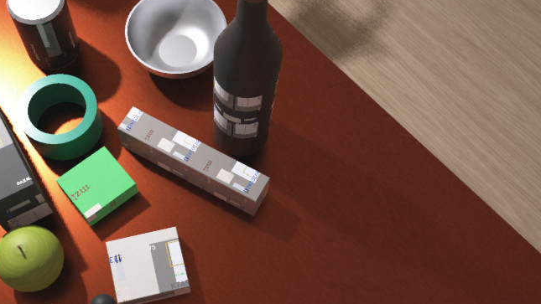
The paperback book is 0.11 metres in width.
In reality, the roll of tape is 0.1 metres wide.
